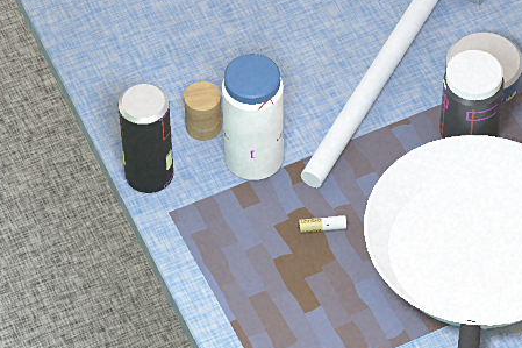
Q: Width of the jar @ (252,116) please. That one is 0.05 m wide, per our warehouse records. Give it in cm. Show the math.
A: Actual size: about 5.0 cm (given)
No estimate is needed, so the answer is 5.0 cm.
